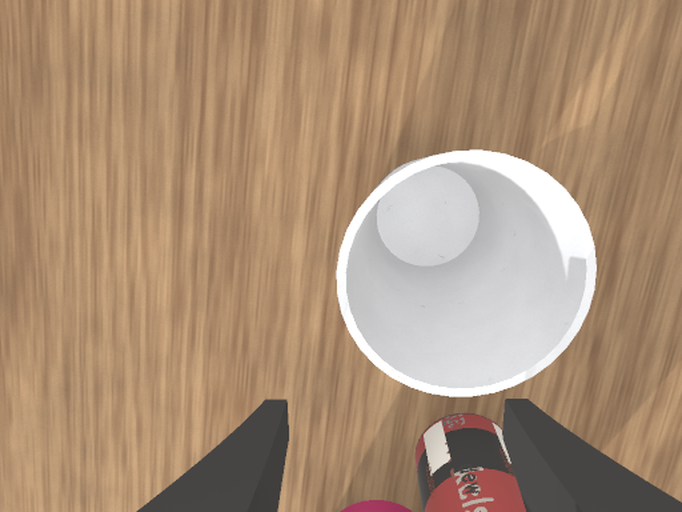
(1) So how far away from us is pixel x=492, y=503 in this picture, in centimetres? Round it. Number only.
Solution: 23
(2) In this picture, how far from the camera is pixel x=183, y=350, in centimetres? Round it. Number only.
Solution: 30
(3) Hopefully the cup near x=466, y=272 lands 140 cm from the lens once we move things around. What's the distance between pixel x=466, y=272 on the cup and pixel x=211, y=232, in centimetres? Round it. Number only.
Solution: 13
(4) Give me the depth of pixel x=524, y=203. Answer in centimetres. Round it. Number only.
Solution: 21
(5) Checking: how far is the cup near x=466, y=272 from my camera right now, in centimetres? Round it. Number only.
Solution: 26
